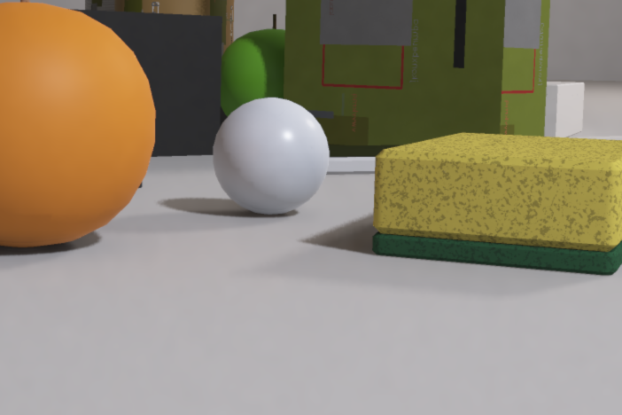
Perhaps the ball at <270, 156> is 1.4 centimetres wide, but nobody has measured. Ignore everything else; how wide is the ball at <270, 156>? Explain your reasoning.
Depth ≈ 39.9 cm
Edges: (213, 156), (328, 156)
Size in pixels = 328 − 213 = 115 px
Focal length ≈ 1190 px
Actual size = depth × size in pixels ÷ focal length = 39.9 × 115 ÷ 1190 = 3.9 cm
